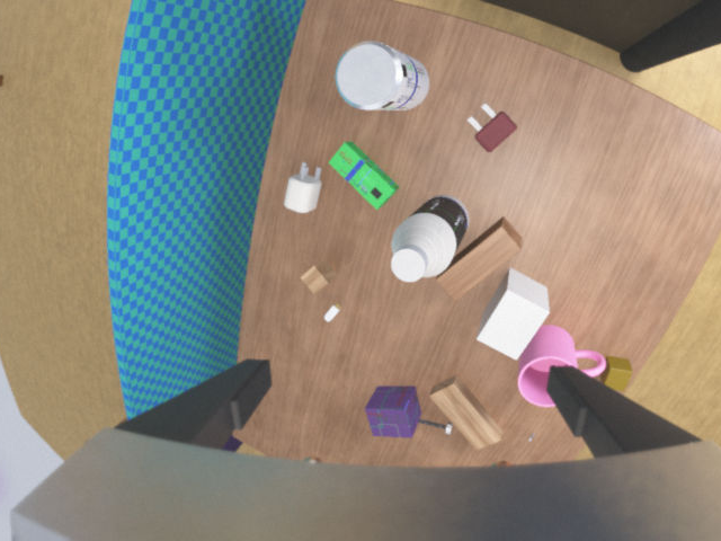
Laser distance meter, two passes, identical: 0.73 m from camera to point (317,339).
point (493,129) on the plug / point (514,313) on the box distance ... 0.233 m
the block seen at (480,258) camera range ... 0.514 m
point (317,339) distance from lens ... 0.73 m
